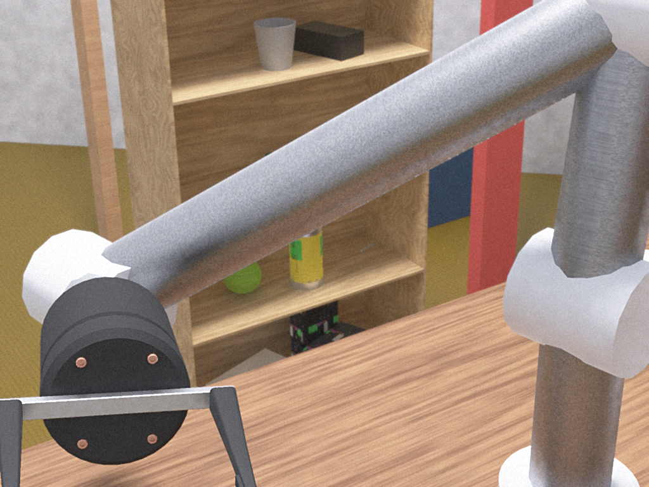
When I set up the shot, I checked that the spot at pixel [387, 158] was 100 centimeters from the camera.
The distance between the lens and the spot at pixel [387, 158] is 100 centimeters.
